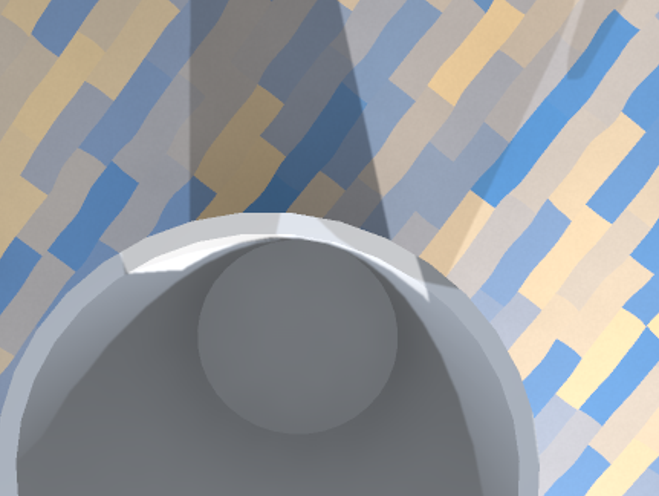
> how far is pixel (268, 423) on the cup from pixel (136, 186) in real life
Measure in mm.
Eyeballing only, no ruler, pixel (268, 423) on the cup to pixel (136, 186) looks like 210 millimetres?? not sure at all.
68
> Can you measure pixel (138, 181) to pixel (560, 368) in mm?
116
